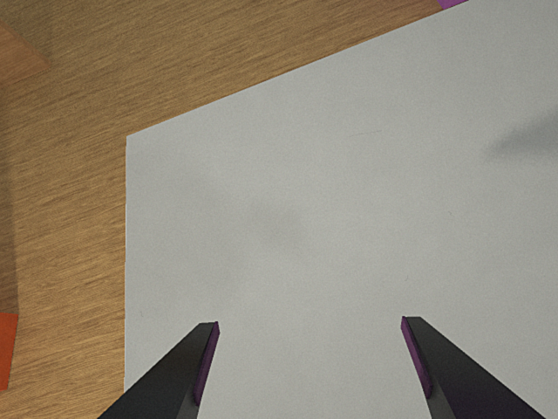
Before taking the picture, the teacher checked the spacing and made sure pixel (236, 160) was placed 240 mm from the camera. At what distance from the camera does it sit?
240 mm

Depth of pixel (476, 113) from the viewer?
194 mm

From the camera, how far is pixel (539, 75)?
191 mm

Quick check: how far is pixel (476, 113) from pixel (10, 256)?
1886 mm

